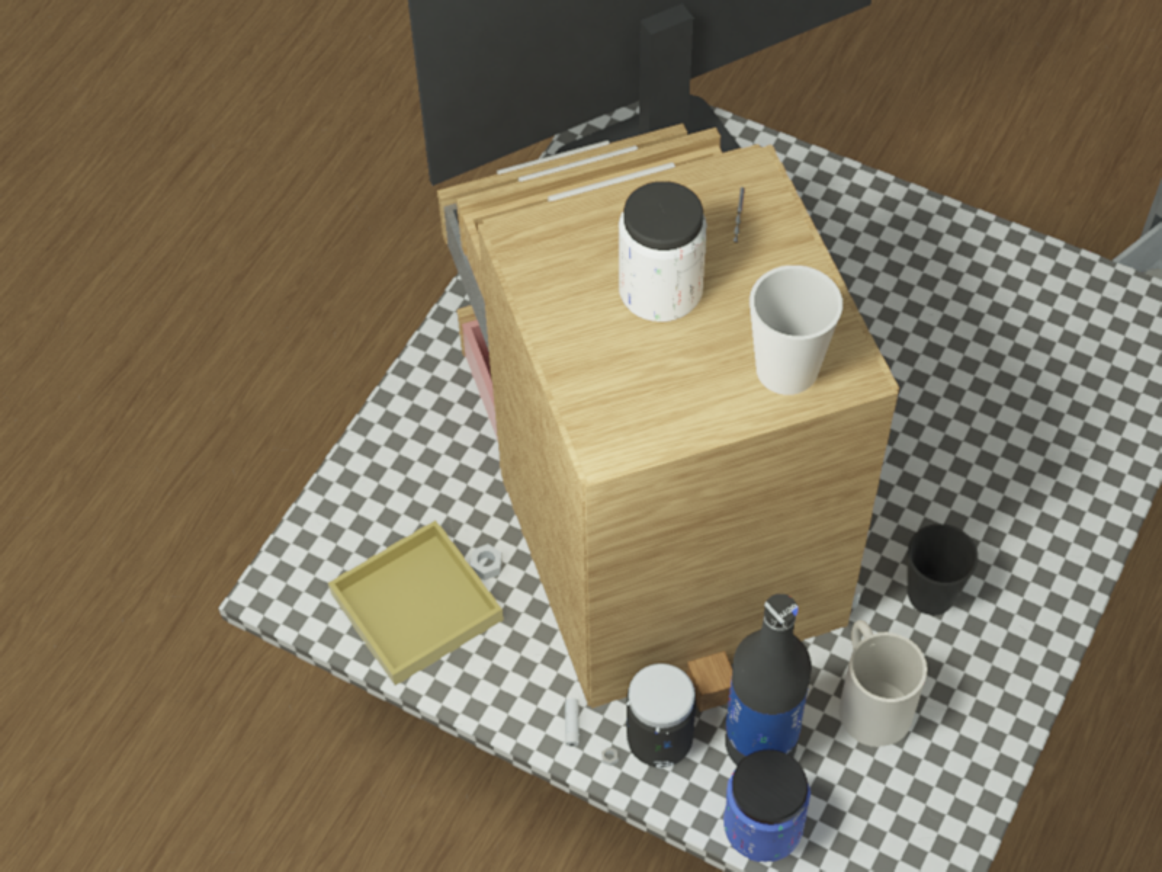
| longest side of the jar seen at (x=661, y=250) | 0.13 meters |
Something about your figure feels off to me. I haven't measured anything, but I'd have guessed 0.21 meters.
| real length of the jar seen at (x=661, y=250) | 0.13 meters |
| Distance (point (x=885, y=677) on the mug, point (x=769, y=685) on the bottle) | 0.25 meters |
